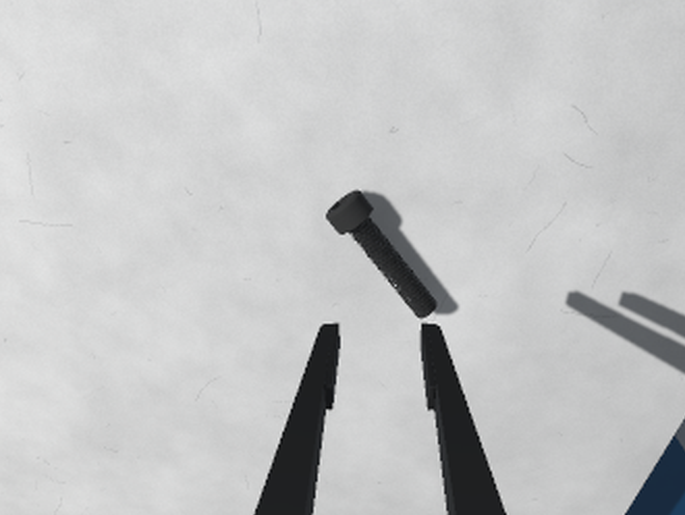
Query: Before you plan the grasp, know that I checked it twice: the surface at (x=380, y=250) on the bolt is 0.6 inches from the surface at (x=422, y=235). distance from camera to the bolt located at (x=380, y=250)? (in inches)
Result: Approximately 5.1 inches.
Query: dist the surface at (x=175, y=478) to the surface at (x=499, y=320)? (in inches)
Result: Approximately 6 inches.
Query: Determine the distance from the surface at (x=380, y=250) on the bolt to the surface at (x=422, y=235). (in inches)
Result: 0.6 inches.
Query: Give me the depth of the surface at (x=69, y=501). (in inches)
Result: Approximately 8.6 inches.
